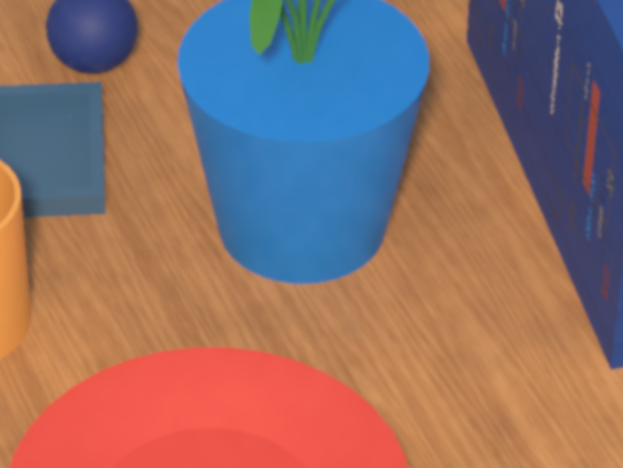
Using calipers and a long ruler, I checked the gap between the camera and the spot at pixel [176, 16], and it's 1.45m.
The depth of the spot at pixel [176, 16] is 1.45m.
